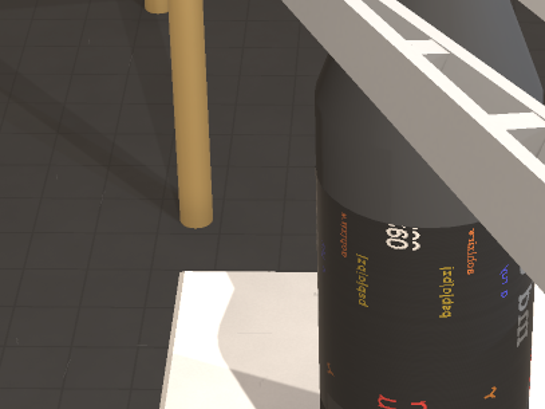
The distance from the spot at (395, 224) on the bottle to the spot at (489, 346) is 5 cm.
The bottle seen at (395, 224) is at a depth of 59 cm.
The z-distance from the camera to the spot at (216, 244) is 192 cm.
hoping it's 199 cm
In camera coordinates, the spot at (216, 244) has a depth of 192 cm.
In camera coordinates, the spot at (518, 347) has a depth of 62 cm.
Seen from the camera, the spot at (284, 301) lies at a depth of 76 cm.
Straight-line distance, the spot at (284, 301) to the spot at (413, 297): 16 cm.
